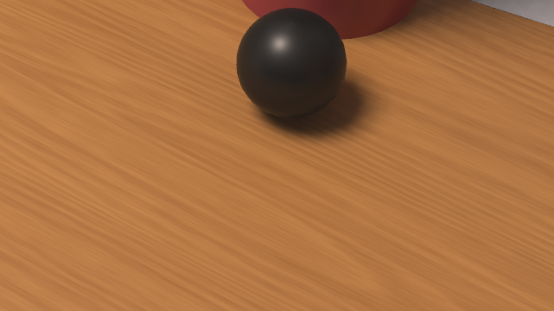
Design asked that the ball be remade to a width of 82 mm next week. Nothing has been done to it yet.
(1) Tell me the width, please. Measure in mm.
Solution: 39 mm
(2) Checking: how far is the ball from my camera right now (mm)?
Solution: 552 mm
